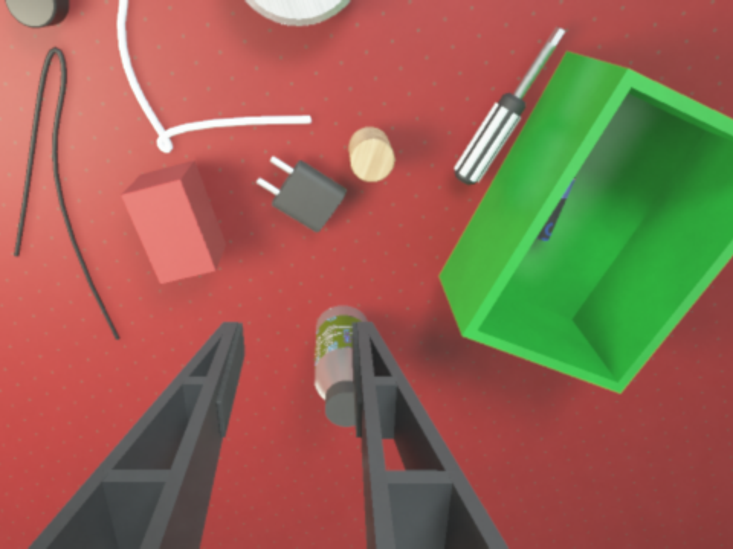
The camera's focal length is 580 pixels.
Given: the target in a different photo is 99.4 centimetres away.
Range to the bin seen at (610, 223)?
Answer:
45.2 centimetres
